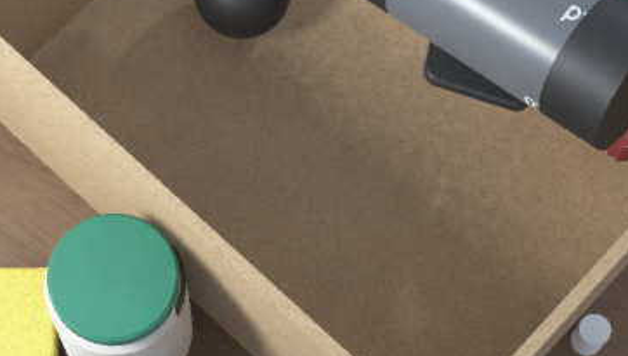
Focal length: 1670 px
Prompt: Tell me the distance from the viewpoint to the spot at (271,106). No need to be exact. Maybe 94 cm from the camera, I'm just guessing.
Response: About 114 cm.

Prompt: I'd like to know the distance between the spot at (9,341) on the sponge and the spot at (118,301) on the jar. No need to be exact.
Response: About 13 cm.

